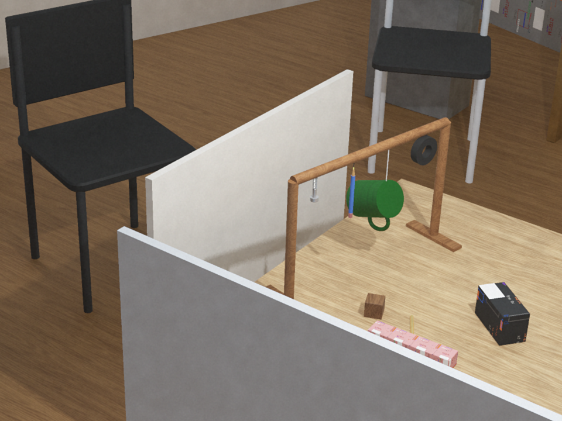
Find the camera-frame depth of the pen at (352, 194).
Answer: 2.57 m
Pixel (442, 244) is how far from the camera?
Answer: 2.82 m
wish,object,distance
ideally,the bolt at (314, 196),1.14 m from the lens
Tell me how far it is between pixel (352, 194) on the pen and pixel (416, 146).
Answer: 0.21 m
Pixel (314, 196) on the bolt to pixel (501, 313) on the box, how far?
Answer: 0.47 m
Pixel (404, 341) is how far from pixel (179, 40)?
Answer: 3.51 m
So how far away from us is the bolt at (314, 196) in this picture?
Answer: 2.49 m
